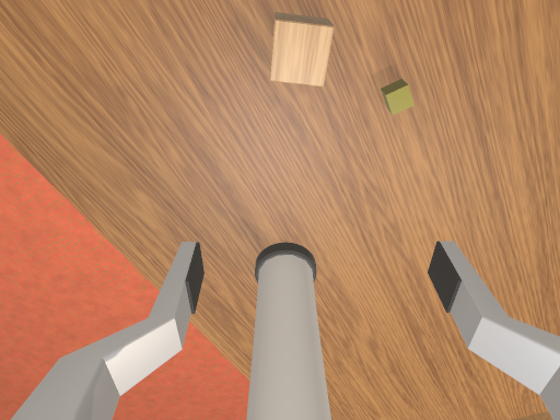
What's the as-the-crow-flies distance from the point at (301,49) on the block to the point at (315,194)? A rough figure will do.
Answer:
Approx. 19 centimetres.
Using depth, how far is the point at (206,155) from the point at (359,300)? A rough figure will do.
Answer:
Approx. 33 centimetres.
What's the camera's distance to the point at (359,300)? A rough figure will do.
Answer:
Approx. 59 centimetres.
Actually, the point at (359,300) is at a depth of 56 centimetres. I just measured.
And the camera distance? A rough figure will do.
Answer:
56 centimetres.
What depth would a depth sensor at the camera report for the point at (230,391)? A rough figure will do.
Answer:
Approx. 226 centimetres.
